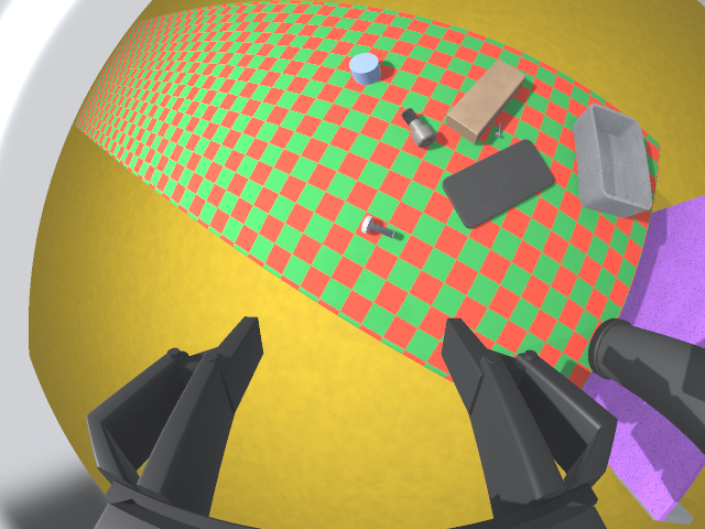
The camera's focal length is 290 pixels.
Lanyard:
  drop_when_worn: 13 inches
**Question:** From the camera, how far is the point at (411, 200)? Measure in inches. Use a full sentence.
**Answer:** The depth at the point at (411, 200) is 15 inches.

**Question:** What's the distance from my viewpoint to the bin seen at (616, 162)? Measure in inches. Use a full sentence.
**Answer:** The depth at the bin seen at (616, 162) is 12 inches.

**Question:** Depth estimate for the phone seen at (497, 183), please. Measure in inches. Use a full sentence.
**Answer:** The phone seen at (497, 183) is at a depth of 13 inches.

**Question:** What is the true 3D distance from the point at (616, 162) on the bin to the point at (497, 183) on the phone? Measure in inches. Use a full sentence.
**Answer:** Measured point to point, the point at (616, 162) on the bin and the point at (497, 183) on the phone are 9 inches apart.

